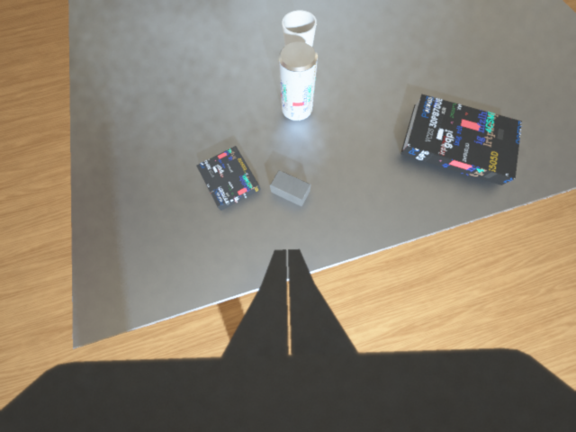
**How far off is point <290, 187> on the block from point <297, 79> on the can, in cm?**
~18.3 cm

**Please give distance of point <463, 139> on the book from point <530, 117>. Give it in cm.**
~19.1 cm

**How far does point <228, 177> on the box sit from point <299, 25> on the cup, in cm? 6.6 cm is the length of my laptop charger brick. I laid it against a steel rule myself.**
~34.8 cm

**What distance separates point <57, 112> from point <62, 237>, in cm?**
~89.3 cm

